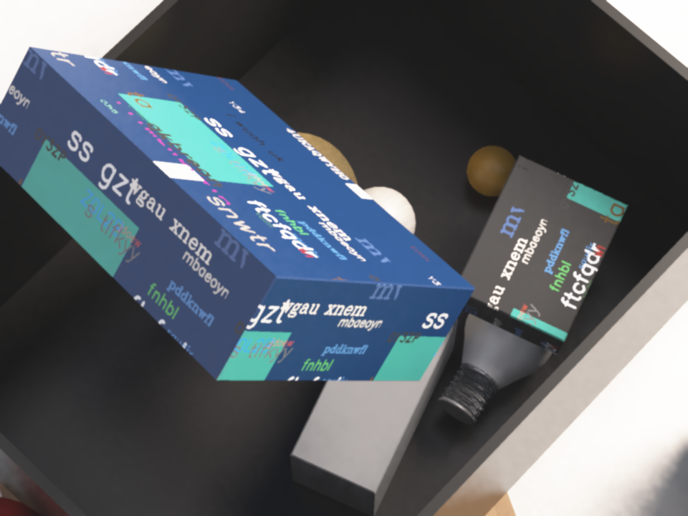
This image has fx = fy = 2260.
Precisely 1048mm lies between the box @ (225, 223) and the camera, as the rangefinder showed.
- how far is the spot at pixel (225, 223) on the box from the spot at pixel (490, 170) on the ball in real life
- 328mm
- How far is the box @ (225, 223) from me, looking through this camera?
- 1048mm
